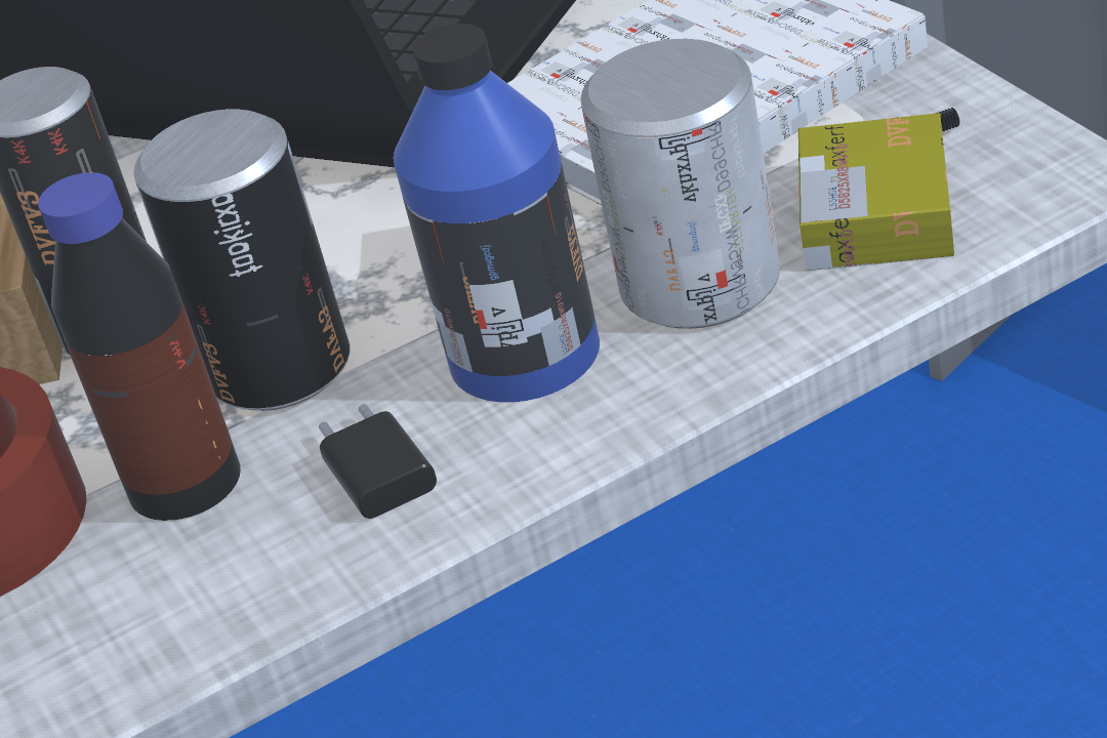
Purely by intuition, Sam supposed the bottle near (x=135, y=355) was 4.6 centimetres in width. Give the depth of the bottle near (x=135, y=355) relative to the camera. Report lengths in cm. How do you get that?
Actual span: about 4.8 cm
Endpoints: (76, 367), (189, 323)
Span in pixels = sqrt((189 - 76)^2 + (367 - 323)^2) = 121 px
Focal length: about 2270 px
Distance from the camera = focal length * actual span / span in pixels = 2270 * 4.8 / 121 = 90.0 cm
